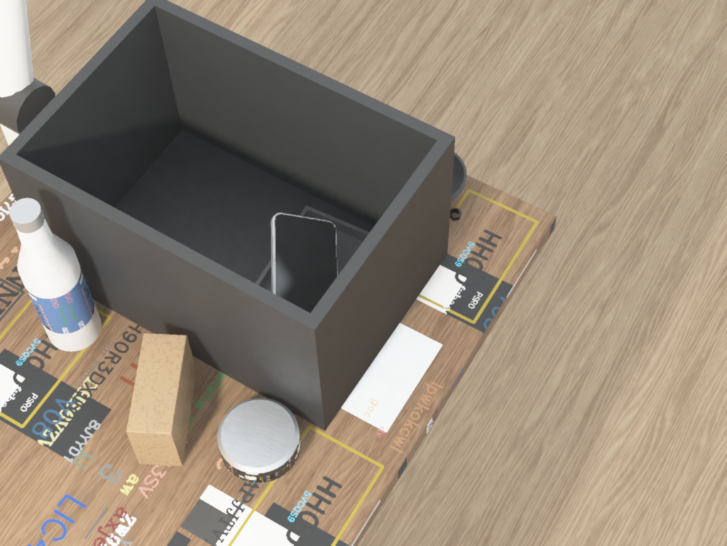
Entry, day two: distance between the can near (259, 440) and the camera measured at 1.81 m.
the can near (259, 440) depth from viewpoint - 1.81 m
